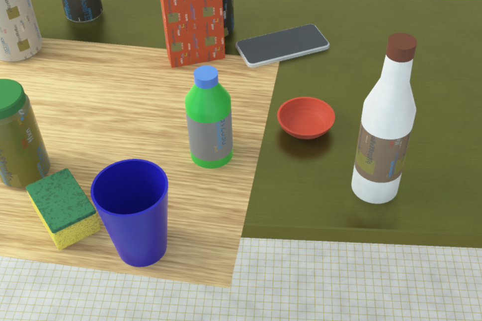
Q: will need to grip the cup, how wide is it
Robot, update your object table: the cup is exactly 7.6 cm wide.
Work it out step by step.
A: Real size ≈ 7.6 cm (given)
Answer: 7.6 cm
